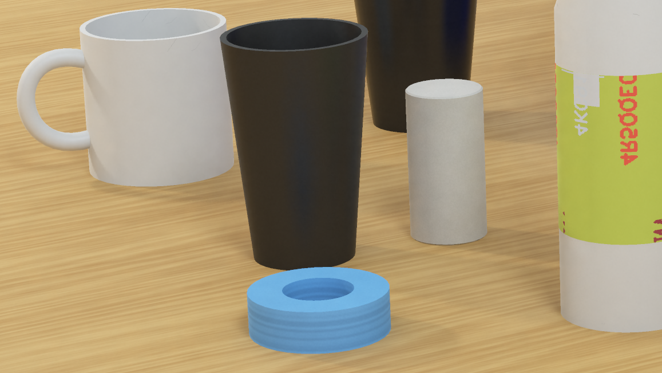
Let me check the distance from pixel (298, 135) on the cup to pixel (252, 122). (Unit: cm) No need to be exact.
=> 2cm
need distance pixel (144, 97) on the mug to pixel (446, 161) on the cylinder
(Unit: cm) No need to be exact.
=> 20cm
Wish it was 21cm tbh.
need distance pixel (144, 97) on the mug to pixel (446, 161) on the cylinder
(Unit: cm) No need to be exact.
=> 20cm
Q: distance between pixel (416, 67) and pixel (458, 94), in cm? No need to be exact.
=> 21cm
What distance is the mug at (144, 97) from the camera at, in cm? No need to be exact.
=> 143cm
